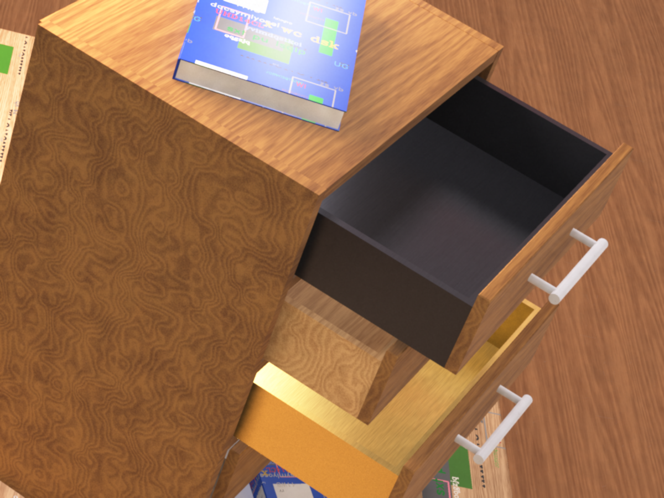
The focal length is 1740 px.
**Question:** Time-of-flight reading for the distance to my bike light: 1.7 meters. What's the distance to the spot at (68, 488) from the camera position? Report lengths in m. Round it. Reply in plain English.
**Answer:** The depth of the spot at (68, 488) is 1.8 meters.

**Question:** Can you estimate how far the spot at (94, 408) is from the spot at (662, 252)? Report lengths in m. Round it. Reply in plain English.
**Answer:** The 3D distance between the spot at (662, 252) and the spot at (94, 408) comes to 2.7 meters.

